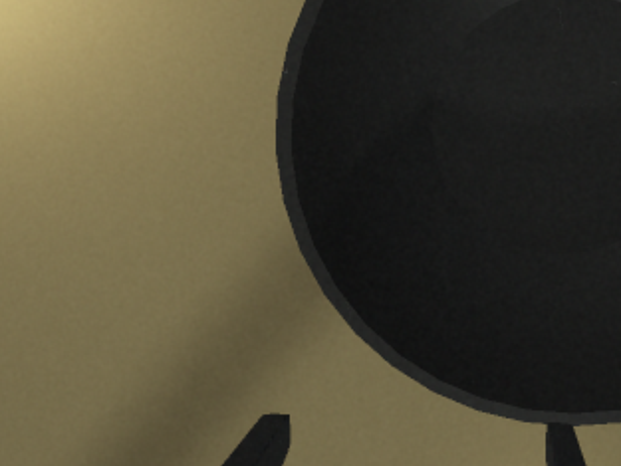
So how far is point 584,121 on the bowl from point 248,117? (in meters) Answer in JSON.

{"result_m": 0.08}

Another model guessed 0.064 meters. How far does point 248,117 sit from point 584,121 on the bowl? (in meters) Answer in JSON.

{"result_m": 0.08}

